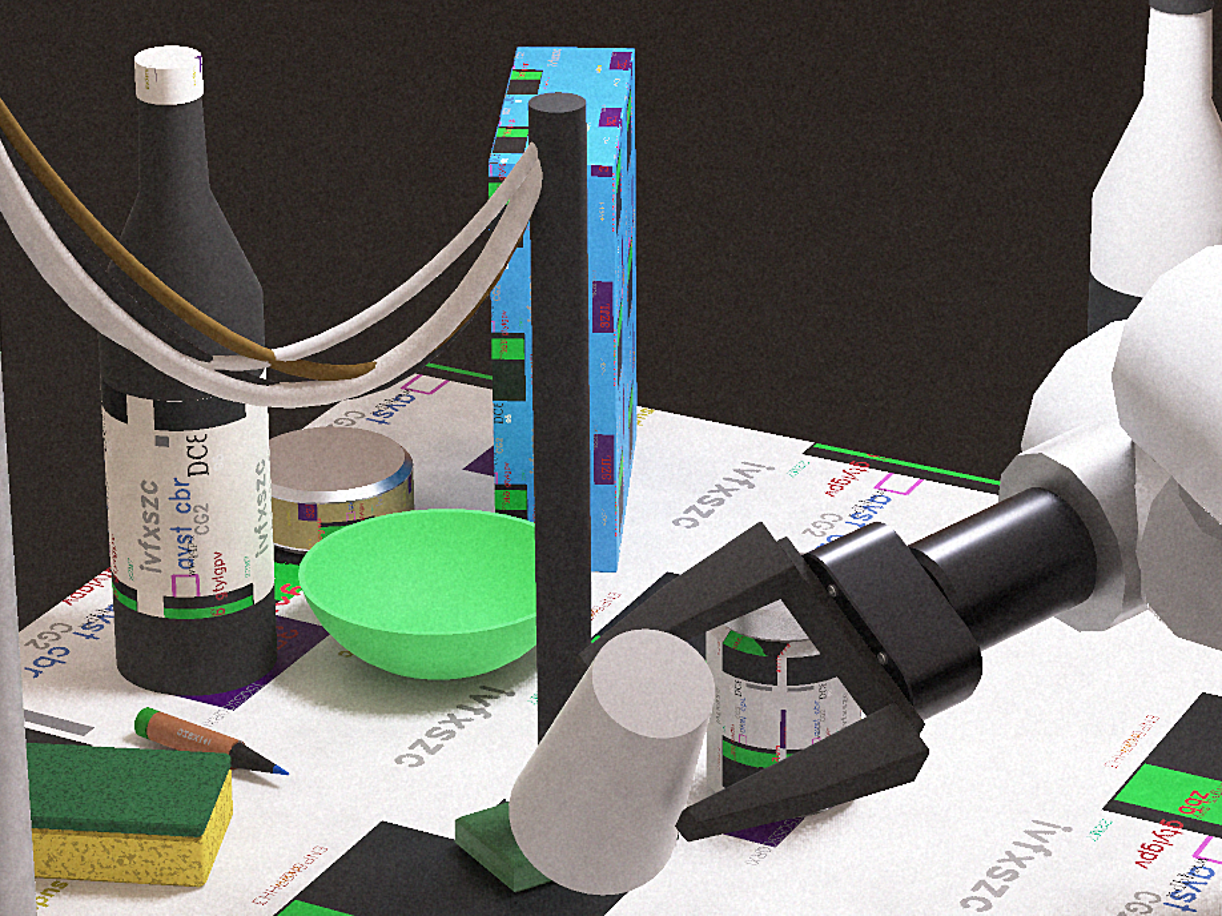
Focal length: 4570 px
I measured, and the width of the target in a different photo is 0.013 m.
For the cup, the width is 0.06 m.
